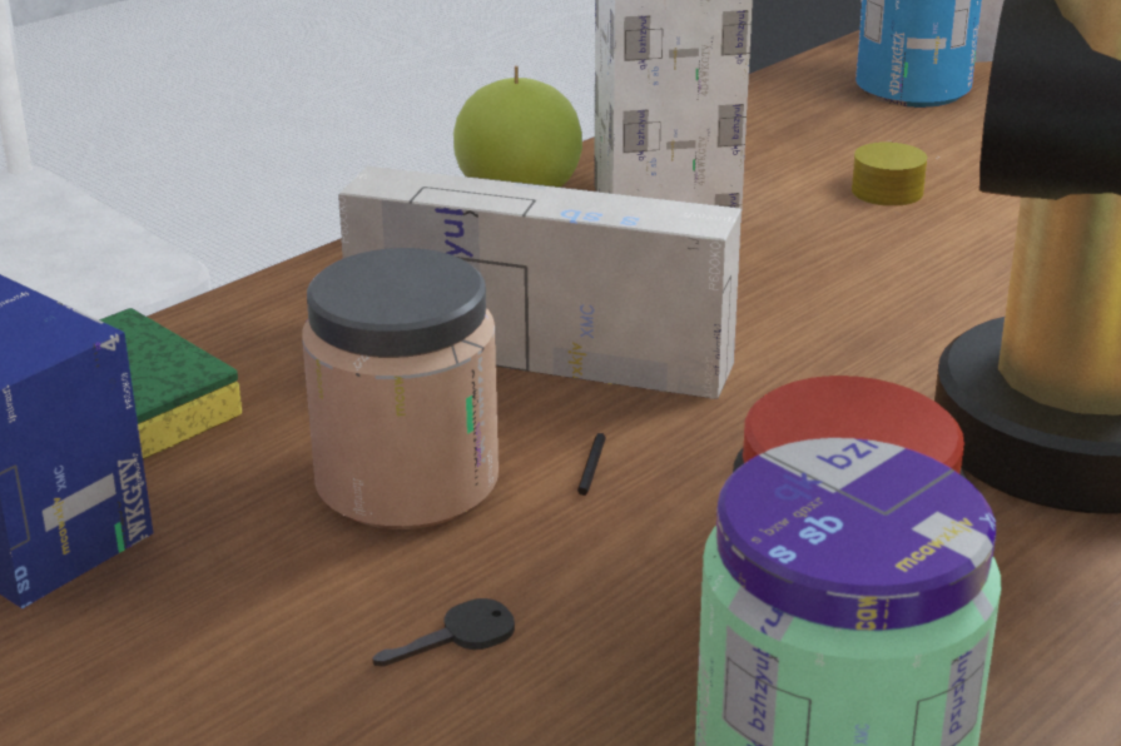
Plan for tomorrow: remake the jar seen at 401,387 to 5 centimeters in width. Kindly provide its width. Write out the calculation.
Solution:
Depth ≈ 68.9 cm
Opposite edges: (306, 392), (495, 385)
Span in the image = √((495 - 306)² + (392 - 385)²) = 189 px
Focal length ≈ 1700 px
Physical span = depth · span in the image / focal length = 68.9 · 189 / 1700 = 7.7 cm
